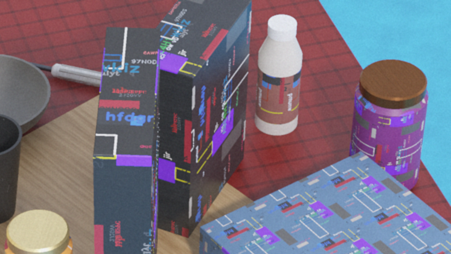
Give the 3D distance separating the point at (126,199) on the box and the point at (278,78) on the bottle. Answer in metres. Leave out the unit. 0.42
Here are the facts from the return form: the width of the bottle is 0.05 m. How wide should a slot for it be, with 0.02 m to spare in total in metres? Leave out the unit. 0.07
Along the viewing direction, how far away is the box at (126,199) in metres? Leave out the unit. 1.87
